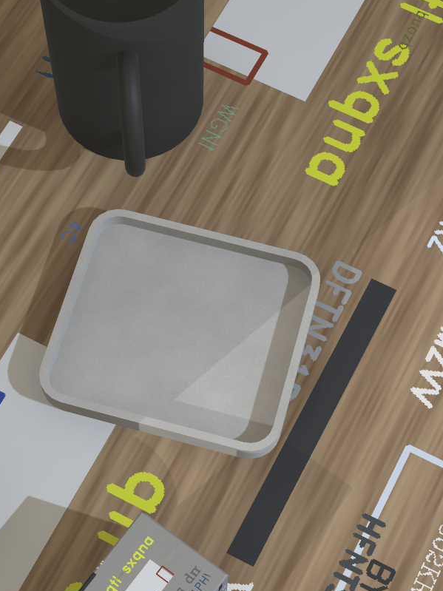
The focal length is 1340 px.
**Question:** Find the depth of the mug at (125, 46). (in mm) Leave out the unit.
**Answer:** 607

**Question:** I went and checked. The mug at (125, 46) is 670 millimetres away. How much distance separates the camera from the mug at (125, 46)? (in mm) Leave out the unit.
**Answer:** 670

